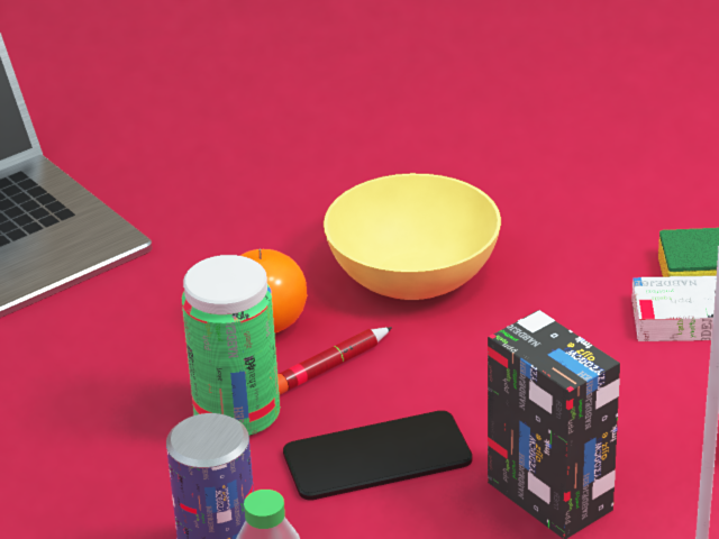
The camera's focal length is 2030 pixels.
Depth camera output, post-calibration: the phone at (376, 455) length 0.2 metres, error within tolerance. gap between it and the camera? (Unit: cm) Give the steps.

True span ≈ 20.0 cm (from the question)
Edges: (290, 473), (462, 436)
Span in pixels = √((462 - 290)² + (473 - 436)²) = 176 px
Depth = focal length × true span / span in pixels = 2030 × 20.0 / 176 = 230.7 cm
